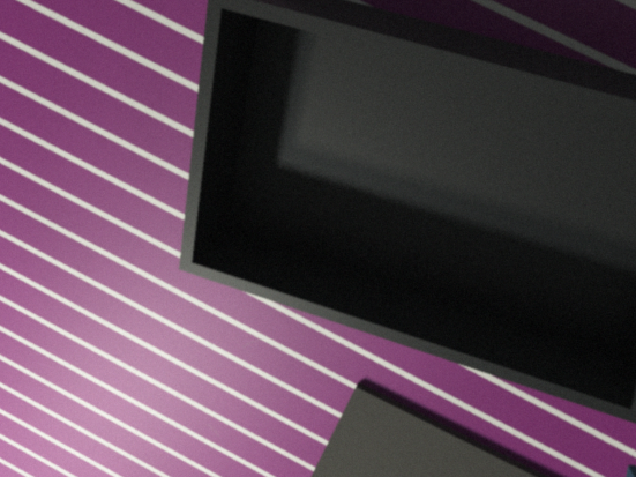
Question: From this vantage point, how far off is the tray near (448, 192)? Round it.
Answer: Around 0.21 m.

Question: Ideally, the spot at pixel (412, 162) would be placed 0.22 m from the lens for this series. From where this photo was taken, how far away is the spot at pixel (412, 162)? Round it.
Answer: I'd estimate 0.21 m.

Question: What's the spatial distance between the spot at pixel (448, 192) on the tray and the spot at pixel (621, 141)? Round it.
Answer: They're about 0.05 m apart.

